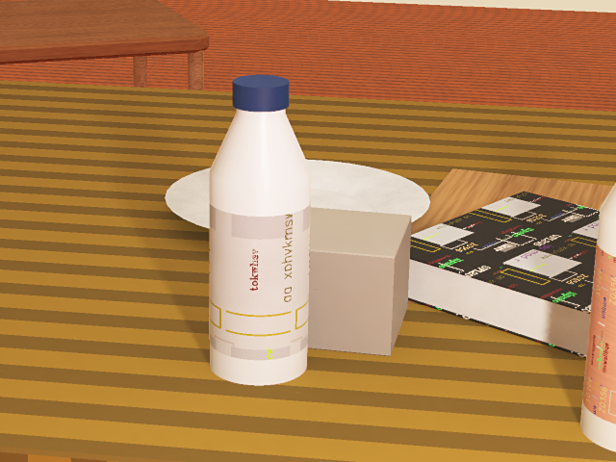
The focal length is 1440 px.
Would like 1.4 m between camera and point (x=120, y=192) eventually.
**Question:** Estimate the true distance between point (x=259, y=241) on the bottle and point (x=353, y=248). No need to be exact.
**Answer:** 0.08 m

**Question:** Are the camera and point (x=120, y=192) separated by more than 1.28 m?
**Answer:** no

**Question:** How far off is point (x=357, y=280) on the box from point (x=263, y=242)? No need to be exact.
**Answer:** 0.08 m

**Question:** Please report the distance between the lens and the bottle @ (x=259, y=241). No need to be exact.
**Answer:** 0.76 m

